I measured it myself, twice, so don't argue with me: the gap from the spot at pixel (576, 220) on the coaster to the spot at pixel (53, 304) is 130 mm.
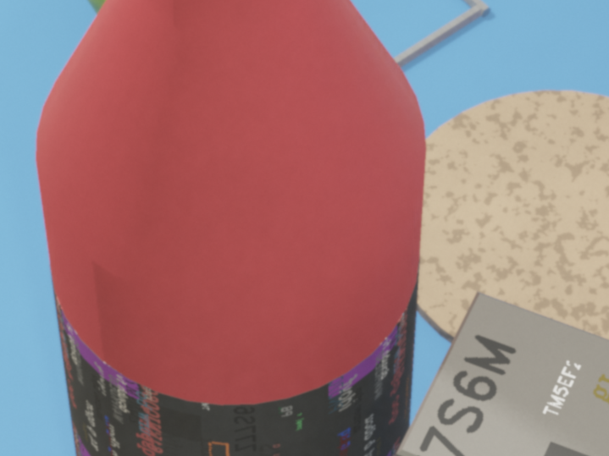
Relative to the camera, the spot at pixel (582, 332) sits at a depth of 441 mm.
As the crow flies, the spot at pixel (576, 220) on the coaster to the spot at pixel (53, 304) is 130 mm.
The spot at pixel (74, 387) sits 499 mm from the camera.
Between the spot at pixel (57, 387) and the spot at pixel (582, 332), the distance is 217 mm.
